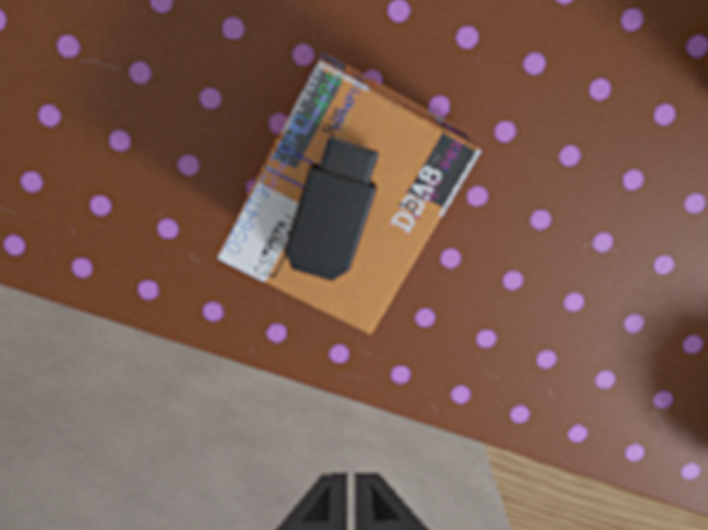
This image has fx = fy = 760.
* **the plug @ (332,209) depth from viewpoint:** 25.7 cm.
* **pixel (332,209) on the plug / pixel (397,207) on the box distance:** 2.6 cm.
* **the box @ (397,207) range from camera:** 26.9 cm.
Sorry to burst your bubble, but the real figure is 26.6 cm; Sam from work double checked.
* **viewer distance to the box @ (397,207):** 26.6 cm.
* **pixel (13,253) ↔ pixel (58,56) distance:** 8.7 cm.
